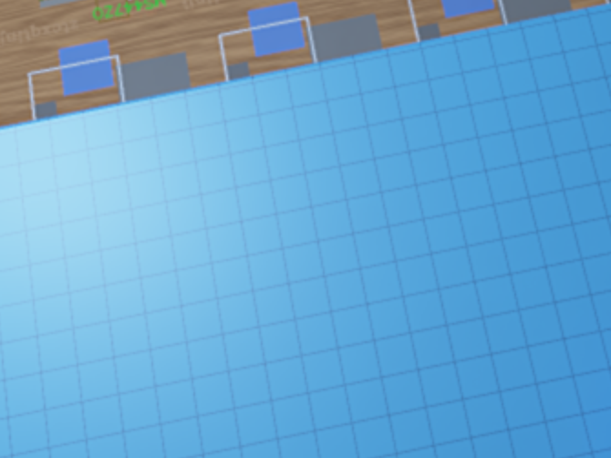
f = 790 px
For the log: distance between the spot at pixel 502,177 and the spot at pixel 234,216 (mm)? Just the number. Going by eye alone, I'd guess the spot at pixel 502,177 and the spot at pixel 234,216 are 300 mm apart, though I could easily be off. 101
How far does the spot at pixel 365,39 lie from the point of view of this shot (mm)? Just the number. 1199
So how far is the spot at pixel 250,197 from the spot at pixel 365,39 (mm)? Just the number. 945
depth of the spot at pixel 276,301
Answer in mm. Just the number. 293
